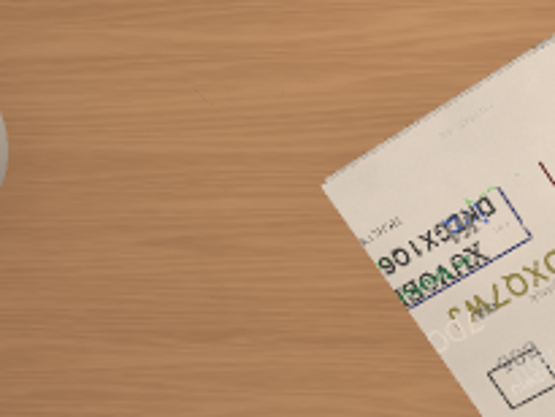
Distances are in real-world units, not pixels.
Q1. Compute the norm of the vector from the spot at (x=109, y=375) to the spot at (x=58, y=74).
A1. Somewhere around 14.2 cm.

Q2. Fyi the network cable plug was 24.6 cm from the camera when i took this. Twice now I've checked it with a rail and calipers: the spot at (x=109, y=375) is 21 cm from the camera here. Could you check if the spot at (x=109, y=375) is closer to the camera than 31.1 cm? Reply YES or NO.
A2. YES.

